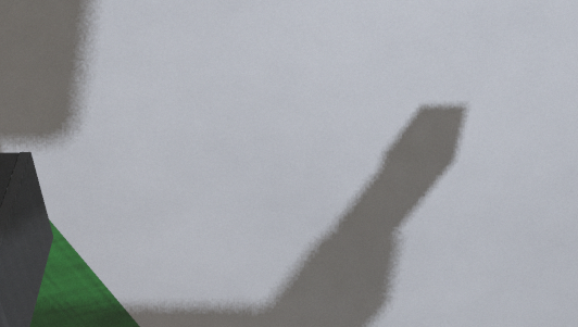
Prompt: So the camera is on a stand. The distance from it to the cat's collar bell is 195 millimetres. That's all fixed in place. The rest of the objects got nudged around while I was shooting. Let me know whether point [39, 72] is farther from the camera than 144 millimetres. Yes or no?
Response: Yes.

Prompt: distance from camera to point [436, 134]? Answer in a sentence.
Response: The range from the camera to point [436, 134] is 217 millimetres.

